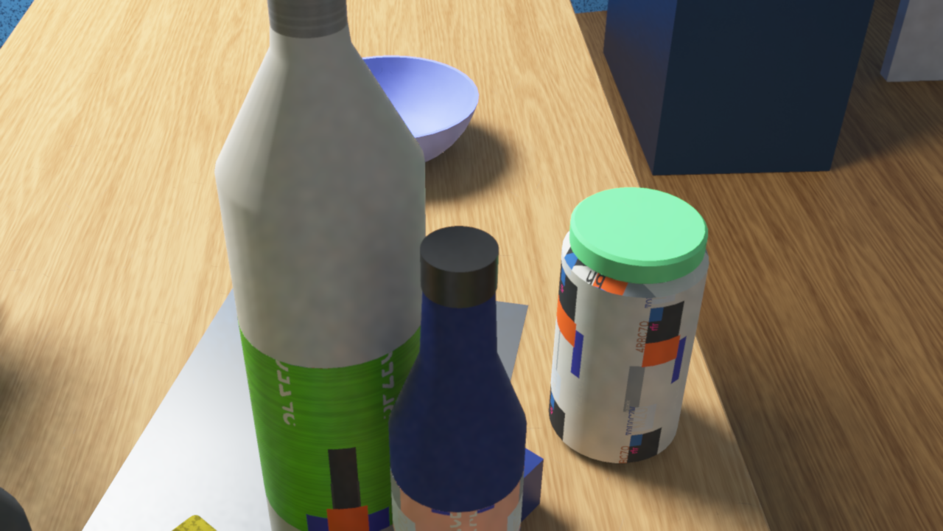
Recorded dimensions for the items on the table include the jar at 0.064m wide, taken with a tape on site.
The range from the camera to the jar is 0.451m.
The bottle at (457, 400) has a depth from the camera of 0.342m.
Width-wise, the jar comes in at 0.064m.
